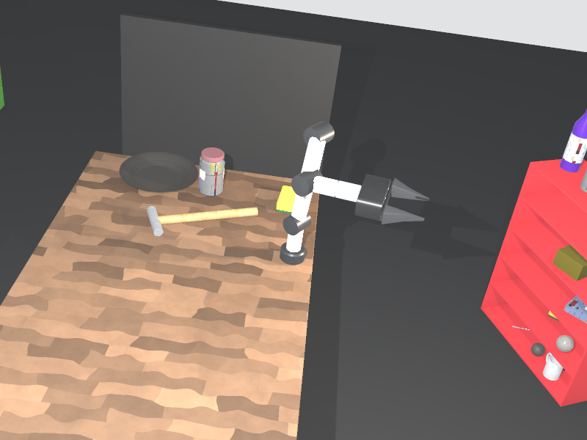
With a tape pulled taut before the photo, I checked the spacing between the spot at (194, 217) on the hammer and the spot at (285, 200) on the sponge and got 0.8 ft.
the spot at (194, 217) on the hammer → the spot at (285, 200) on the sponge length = 0.8 ft
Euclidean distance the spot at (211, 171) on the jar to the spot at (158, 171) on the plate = 0.6 ft
